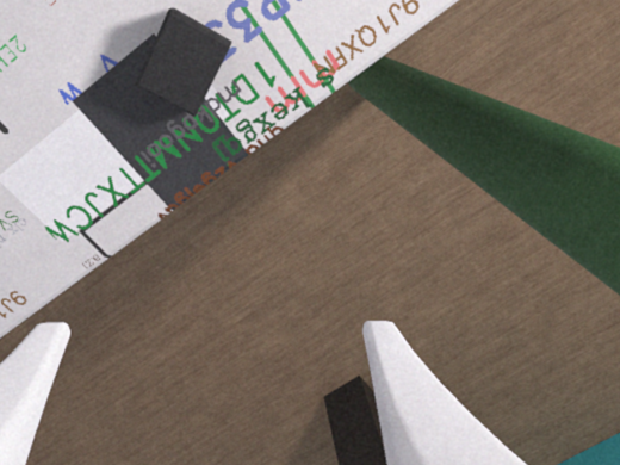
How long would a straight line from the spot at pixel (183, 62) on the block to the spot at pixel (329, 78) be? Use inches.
2.2
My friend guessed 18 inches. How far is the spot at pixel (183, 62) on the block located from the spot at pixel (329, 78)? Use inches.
2.2
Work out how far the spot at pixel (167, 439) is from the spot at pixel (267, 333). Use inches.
18.8
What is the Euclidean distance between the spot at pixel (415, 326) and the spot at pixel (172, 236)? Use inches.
27.9
